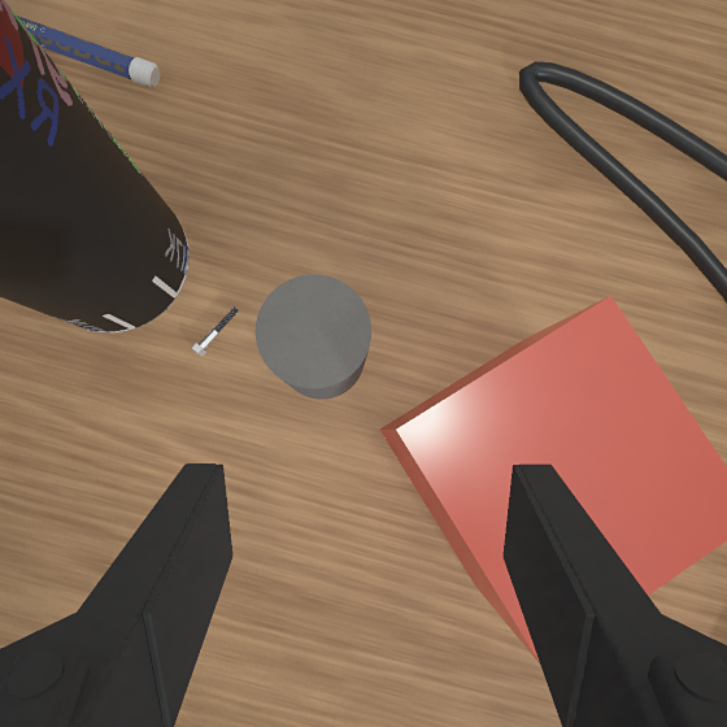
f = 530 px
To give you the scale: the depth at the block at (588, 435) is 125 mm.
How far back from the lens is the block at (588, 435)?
It's 125 mm away.
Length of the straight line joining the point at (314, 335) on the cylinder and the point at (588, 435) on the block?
It comes to 72 mm.
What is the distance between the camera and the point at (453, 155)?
It's 199 mm away.
